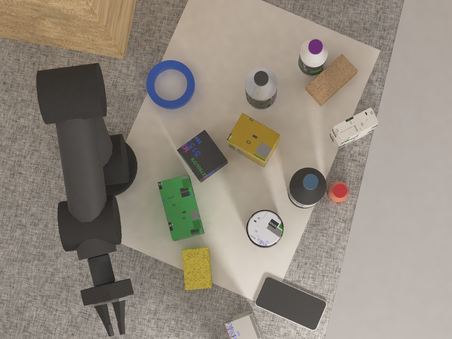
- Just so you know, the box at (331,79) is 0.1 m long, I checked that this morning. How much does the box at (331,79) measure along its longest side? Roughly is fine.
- 0.1 m
